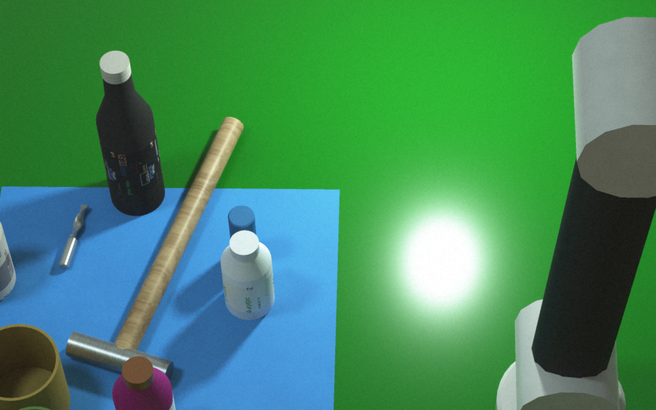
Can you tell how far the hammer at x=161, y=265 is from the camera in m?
2.03 metres
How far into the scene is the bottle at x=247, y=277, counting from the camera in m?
1.95 metres
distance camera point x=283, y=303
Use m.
2.03 metres
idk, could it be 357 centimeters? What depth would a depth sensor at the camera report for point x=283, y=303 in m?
2.03 metres
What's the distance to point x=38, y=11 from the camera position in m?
2.27 metres
